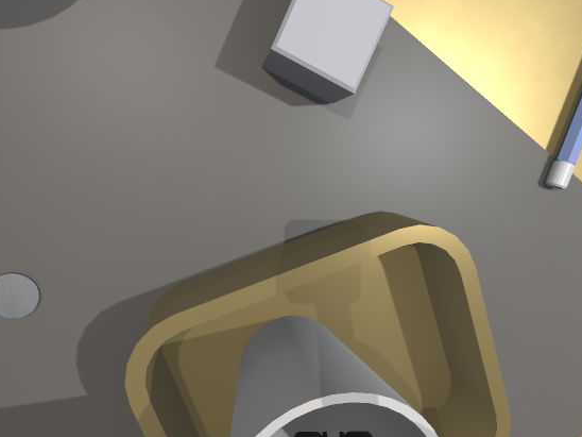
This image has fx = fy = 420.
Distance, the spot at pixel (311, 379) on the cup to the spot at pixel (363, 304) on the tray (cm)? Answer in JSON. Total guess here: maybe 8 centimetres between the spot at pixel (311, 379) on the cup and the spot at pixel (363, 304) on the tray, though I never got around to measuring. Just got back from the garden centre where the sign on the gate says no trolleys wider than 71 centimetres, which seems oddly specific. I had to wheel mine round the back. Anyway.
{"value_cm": 8.5}

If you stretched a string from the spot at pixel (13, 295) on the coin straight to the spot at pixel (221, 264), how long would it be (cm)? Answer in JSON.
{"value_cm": 8.7}

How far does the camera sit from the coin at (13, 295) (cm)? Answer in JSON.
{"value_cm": 18}

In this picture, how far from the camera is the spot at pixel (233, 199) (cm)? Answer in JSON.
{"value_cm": 19.2}

